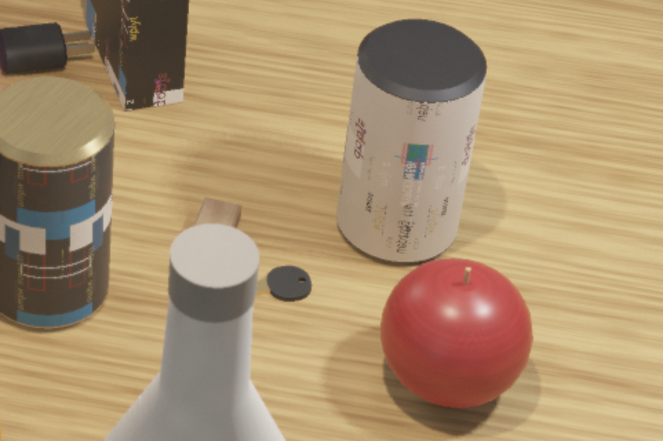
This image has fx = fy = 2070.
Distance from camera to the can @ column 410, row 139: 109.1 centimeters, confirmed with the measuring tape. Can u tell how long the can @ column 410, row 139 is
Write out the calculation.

Depth ≈ 109.1 cm (your figure)
Endpoints: (388, 261), (429, 19)
Size in pixels = √((429 − 388)² + (261 − 19)²) = 245 px
Actual size = depth × size in pixels / focal length = 109.1 × 245 / 2070 = 12.9 cm
